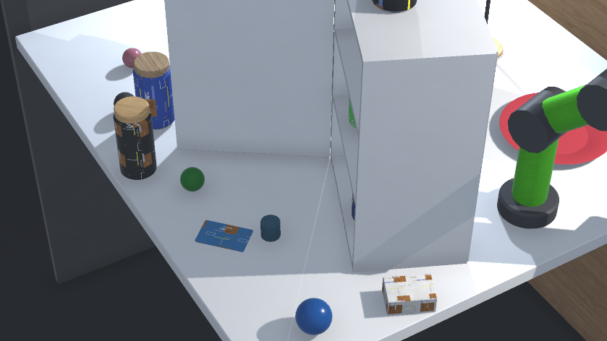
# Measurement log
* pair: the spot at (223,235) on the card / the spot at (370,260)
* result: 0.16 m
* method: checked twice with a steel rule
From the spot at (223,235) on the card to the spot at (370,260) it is 0.16 m.
